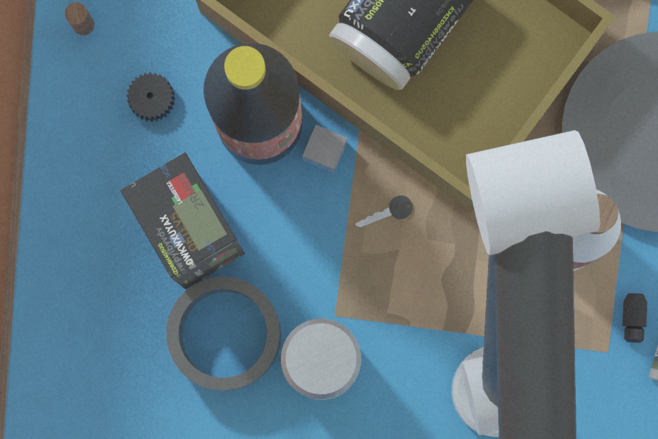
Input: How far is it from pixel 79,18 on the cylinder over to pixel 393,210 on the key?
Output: 1 foot
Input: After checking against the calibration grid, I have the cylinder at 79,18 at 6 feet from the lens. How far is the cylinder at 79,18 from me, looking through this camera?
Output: 6 feet
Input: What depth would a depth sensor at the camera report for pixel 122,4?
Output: 6 feet
